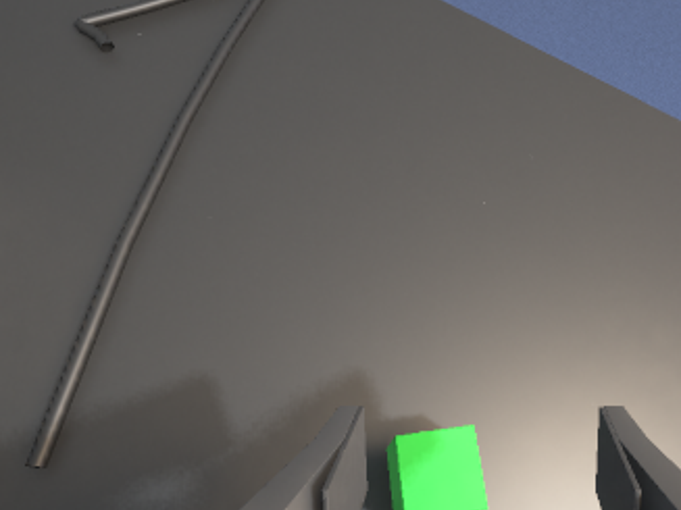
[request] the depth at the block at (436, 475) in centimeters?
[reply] 20.6 cm.
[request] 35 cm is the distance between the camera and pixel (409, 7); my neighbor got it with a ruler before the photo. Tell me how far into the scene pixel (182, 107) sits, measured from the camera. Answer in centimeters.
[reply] 30.9 cm.
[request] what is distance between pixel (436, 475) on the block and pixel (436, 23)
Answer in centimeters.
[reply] 25.5 cm.
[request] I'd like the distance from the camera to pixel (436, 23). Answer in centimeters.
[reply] 34.6 cm.
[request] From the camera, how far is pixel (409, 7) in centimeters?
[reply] 35 cm.
